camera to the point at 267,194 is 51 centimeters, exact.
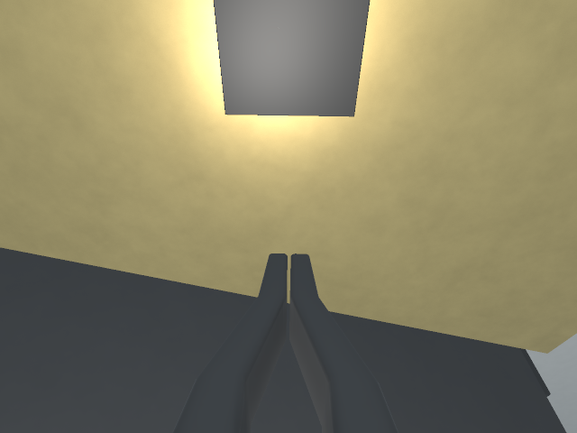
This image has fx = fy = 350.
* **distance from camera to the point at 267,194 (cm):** 51
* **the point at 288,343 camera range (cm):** 68
